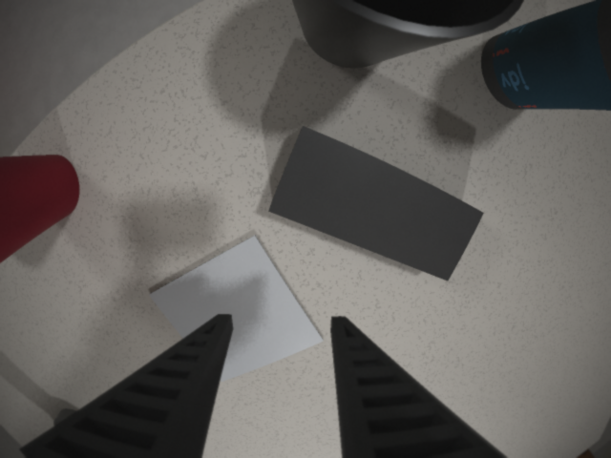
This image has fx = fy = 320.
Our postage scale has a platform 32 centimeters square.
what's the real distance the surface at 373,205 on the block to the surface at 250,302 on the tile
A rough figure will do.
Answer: 11 centimeters.
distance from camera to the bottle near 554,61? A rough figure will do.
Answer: 10 centimeters.
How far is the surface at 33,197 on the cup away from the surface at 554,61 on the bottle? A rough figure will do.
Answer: 28 centimeters.
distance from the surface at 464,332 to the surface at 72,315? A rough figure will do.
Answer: 34 centimeters.
